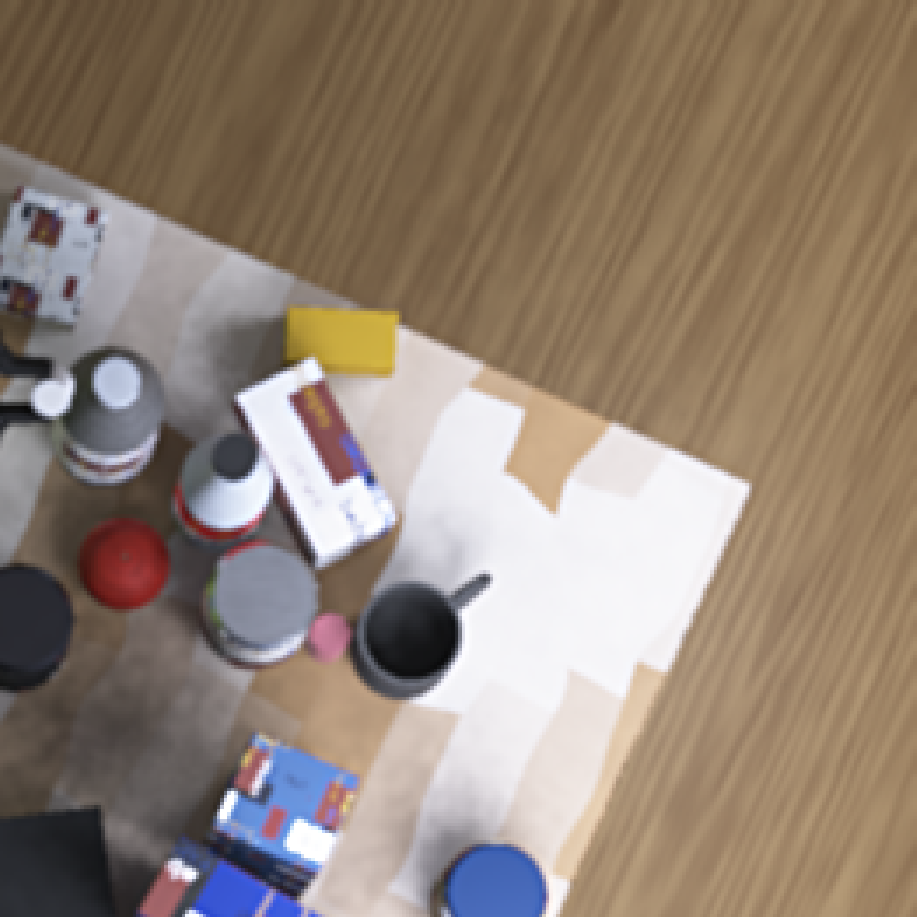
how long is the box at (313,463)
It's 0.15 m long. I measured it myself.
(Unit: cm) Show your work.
Actual size ≈ 15.0 cm (your figure)
Answer: 15.0 cm
